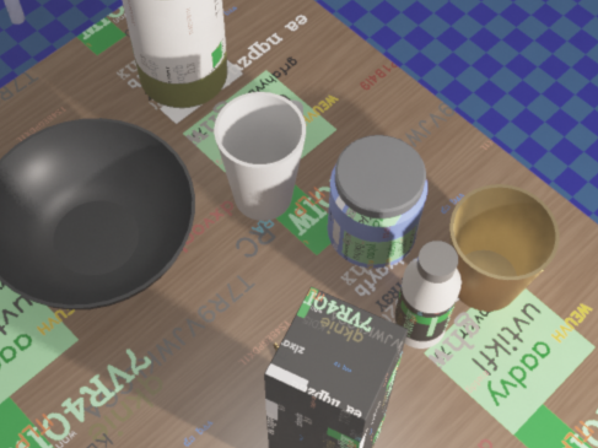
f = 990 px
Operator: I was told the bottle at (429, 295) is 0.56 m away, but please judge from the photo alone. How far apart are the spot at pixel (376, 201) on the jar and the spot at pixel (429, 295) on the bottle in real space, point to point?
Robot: I get 0.089 m.
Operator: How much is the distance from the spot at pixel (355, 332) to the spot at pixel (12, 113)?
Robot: Approximately 0.491 m.
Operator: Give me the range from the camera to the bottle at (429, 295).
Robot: About 0.764 m from the camera.
